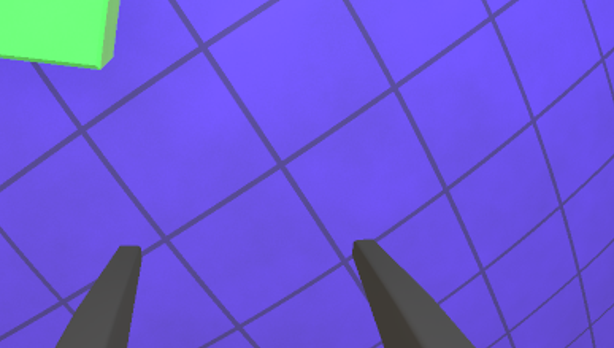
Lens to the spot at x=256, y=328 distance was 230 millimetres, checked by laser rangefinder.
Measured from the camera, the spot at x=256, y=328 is 230 millimetres away.
